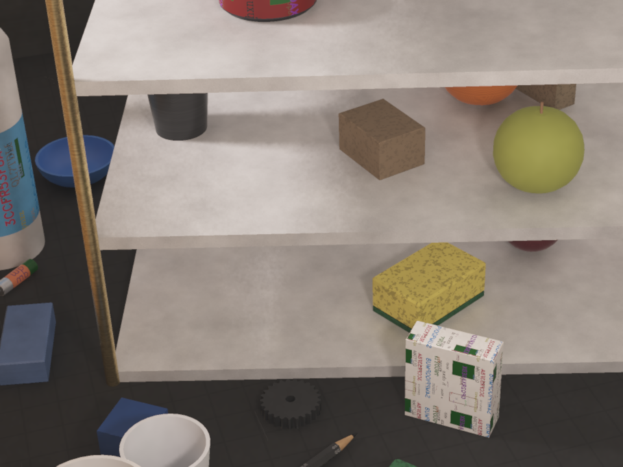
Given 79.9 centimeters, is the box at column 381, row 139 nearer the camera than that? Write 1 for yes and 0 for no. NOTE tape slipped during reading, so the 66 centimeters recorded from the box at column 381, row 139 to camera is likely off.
0
